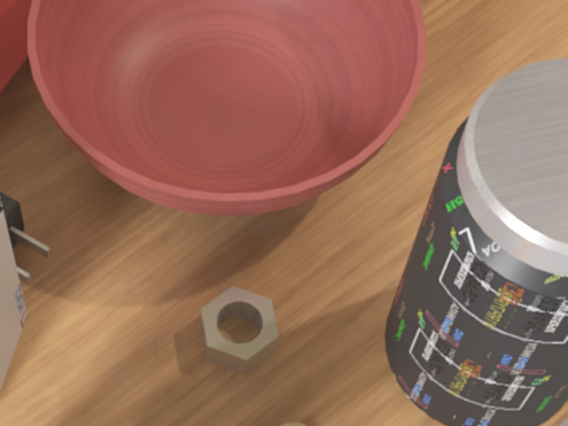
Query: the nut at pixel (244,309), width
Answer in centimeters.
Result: 2.7
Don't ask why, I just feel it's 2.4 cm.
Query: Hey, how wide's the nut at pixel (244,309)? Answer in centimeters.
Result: 2.7
